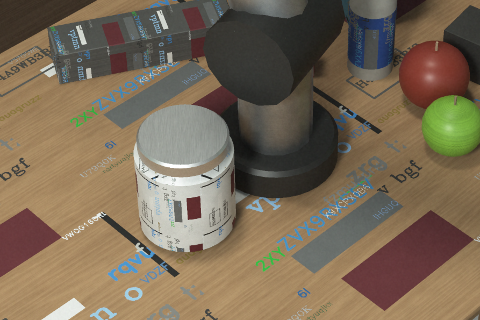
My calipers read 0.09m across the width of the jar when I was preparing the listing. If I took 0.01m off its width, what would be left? 0.08m.
